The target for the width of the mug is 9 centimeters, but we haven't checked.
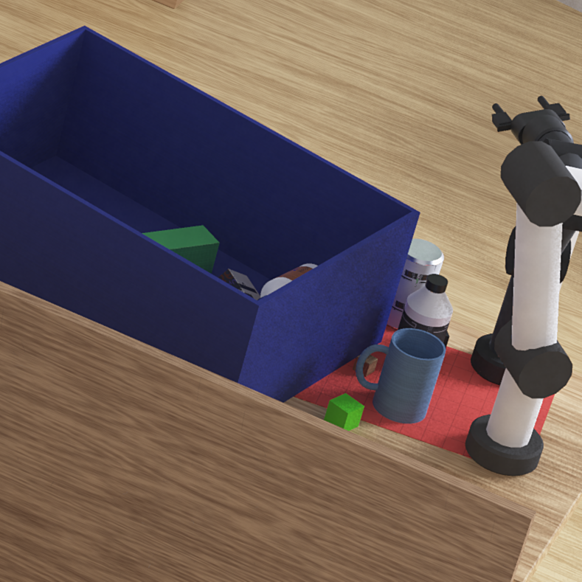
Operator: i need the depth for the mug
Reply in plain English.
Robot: It's about 493 centimeters away.
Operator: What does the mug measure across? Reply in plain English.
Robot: Maybe 11 centimeters.
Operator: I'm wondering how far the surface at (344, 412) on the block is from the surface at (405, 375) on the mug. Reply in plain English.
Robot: Approximately 10 centimeters.
